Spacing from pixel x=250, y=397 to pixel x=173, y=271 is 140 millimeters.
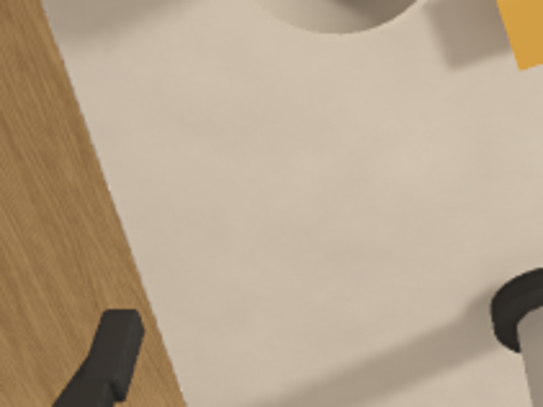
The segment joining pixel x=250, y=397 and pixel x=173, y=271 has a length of 140 millimeters.
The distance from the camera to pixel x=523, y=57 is 275 millimeters.
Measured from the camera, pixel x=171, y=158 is 359 millimeters away.
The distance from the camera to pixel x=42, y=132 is 1148 millimeters.
